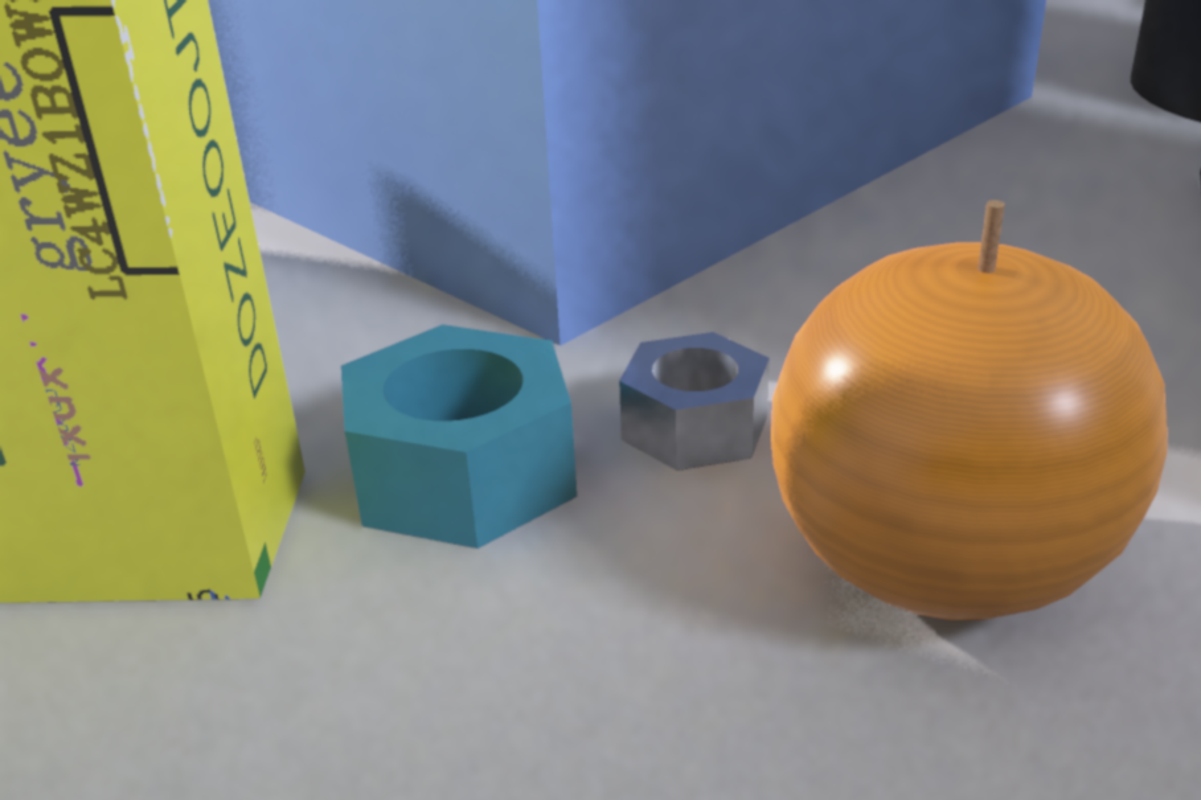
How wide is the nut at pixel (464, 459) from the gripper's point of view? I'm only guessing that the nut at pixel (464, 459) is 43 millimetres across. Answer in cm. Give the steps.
Distance from the camera ≈ 23.1 cm
Edges: (346, 443), (572, 429)
Apparent size = sqrt((572 - 346)^2 + (443 - 429)^2) = 226 px
Focal length ≈ 1350 px
True size = distance from the camera * apparent size / focal length = 23.1 * 226 / 1350 = 3.9 cm
